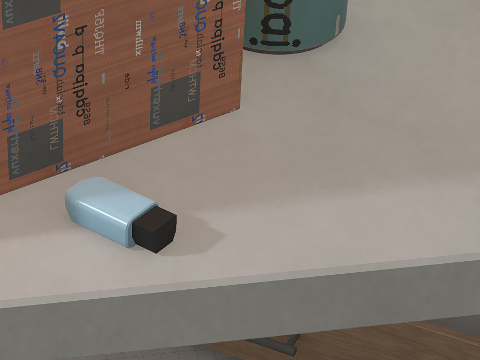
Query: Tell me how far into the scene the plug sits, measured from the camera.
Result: Approximately 56.8 cm.
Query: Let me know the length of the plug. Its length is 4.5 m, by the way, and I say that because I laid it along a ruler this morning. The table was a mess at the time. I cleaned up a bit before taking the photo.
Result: Roughly 4.5 cm. The 4.5 m figure must have the wrong number or unit.
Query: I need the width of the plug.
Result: Somewhere near 2.1 cm.
